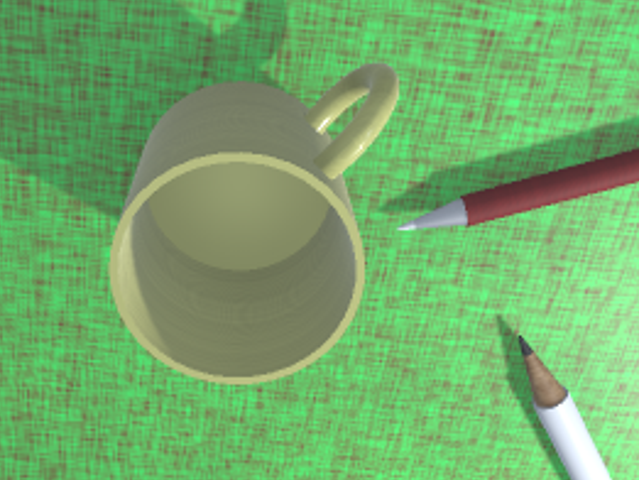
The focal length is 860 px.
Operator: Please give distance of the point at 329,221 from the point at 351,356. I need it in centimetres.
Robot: approx. 7.9 centimetres
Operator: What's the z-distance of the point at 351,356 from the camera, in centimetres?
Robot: approx. 41.5 centimetres
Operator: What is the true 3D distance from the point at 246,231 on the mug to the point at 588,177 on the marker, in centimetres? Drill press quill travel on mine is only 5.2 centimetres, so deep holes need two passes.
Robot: approx. 14.4 centimetres
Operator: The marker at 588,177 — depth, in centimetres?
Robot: approx. 37.4 centimetres
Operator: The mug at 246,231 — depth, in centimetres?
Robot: approx. 38.1 centimetres
